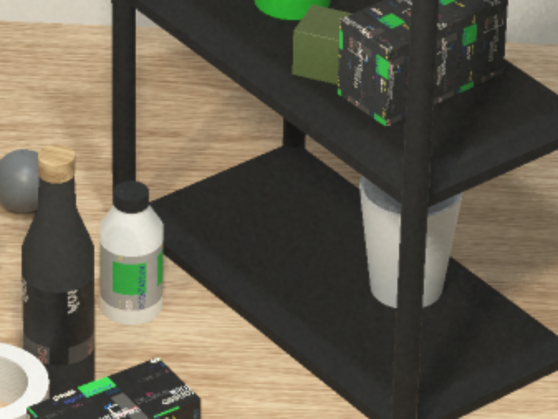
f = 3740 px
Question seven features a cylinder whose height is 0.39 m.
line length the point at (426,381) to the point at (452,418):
0.04 m
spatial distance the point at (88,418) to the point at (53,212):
0.17 m
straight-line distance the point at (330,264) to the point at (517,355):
0.2 m
